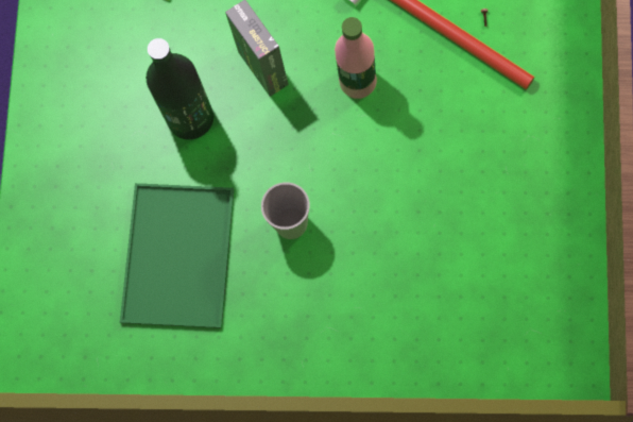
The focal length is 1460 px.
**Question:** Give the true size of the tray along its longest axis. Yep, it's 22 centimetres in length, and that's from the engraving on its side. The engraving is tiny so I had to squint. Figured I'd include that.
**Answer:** 22 centimetres

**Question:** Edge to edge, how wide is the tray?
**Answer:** approx. 15 centimetres

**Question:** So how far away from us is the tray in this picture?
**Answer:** approx. 226 centimetres

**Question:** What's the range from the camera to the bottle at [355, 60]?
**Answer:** approx. 219 centimetres

